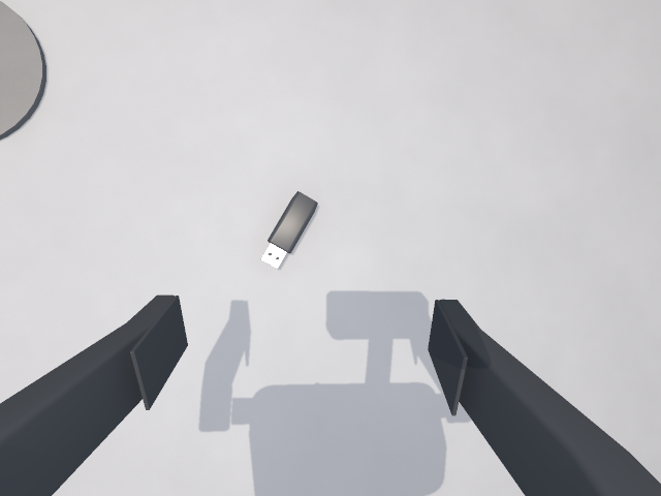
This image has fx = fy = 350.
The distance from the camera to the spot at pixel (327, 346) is 22.3 centimeters.
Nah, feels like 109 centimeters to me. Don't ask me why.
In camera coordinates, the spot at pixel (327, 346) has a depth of 22.3 centimeters.
